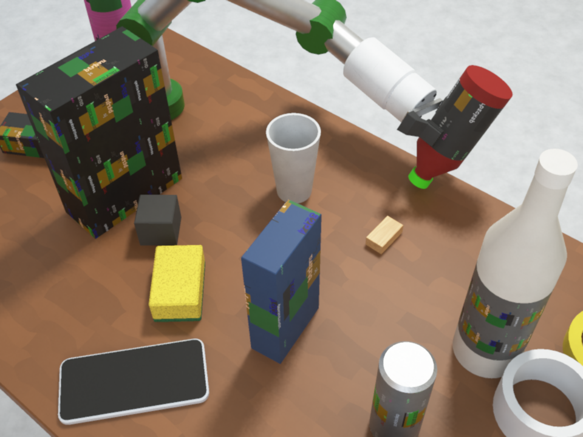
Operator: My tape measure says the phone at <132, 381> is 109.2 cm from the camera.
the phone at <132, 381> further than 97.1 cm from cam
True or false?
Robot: True.
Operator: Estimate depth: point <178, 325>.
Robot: The depth is 116.8 cm.
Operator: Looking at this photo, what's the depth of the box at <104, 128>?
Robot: 115.1 cm from the camera.
